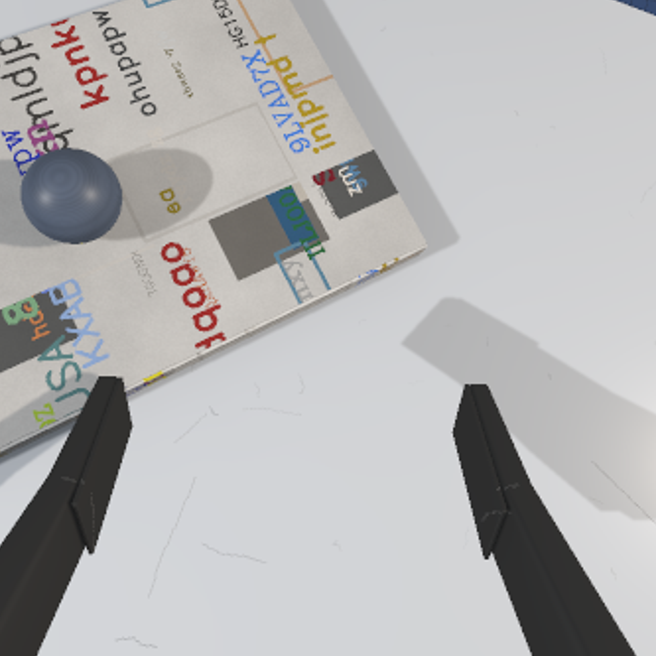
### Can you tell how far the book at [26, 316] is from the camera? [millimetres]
About 184 millimetres.

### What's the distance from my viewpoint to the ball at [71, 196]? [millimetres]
About 166 millimetres.

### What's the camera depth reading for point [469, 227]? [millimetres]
About 227 millimetres.

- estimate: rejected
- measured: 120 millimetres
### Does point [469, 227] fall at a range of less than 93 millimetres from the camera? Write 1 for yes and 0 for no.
0

